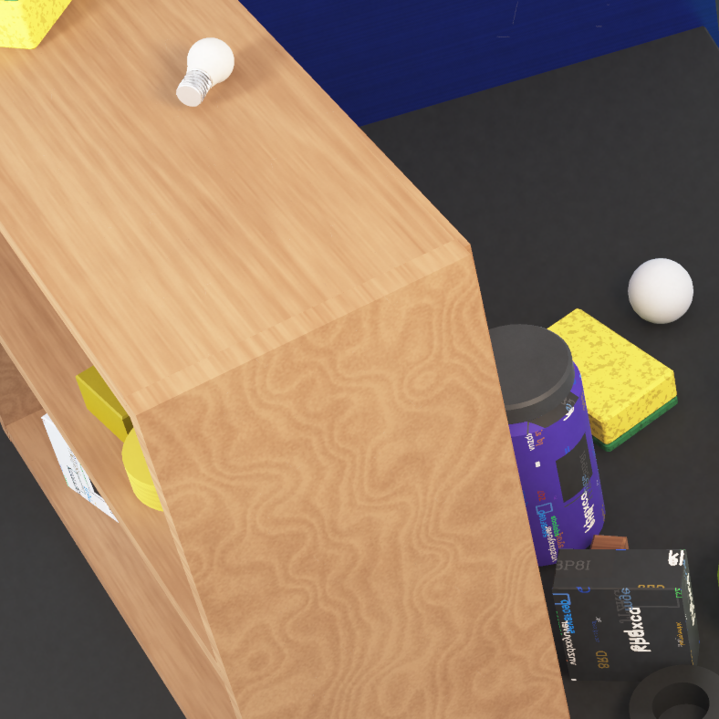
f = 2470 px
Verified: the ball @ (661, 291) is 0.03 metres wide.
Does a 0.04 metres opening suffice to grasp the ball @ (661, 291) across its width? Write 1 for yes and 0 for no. 1
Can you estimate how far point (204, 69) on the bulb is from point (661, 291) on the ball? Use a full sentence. Measured in 3D, the distance from point (661, 291) on the ball to point (204, 69) on the bulb is 0.33 metres.
